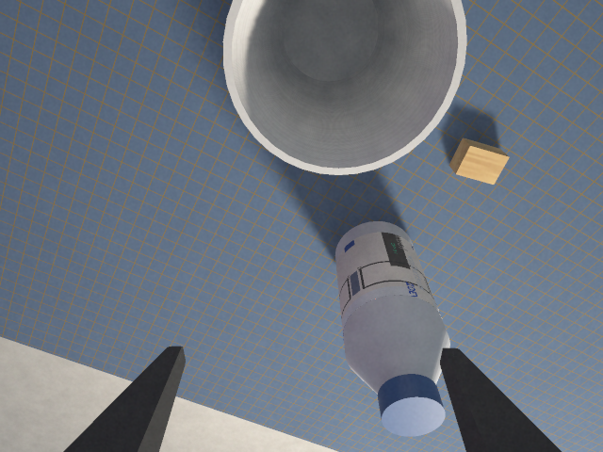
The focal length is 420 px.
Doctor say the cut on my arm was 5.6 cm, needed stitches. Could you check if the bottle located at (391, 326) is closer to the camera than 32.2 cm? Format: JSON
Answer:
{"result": true}
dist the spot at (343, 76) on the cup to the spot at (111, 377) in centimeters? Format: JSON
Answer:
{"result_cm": 154.2}
